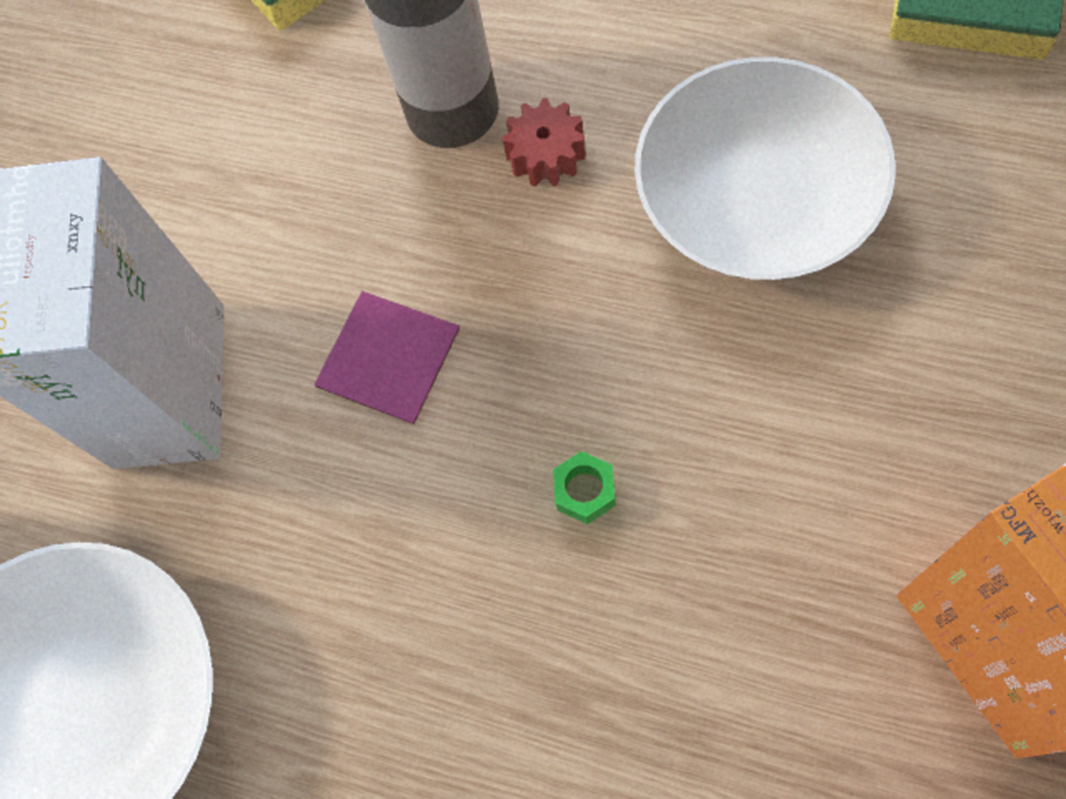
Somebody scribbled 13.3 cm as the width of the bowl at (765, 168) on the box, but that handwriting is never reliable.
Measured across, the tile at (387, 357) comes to 6.4 cm.
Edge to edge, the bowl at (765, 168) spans 14.4 cm.
